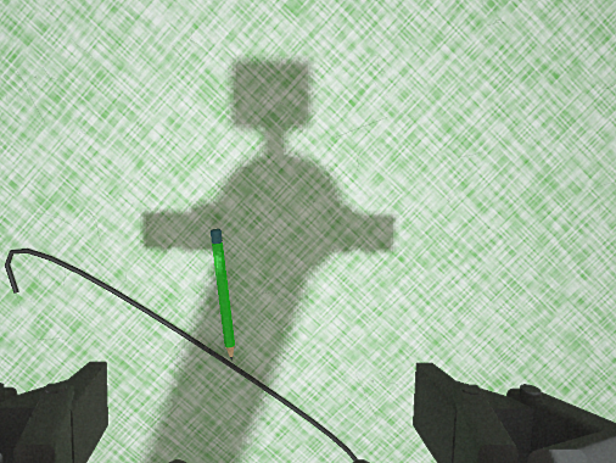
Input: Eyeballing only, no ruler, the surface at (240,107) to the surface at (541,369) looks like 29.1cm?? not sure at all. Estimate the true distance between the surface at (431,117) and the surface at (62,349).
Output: 35.3cm
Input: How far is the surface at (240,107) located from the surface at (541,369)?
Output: 33.2cm
